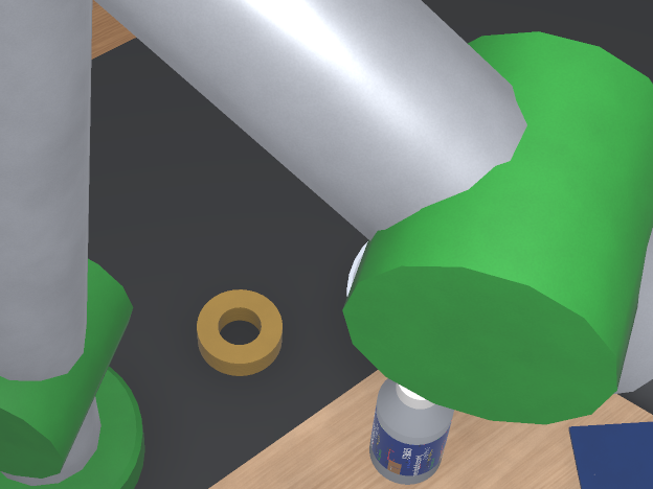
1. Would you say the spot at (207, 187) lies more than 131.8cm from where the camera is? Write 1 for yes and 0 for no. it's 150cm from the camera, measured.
1
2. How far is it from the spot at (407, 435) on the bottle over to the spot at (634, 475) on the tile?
About 23.5cm
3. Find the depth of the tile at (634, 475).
About 133.8cm
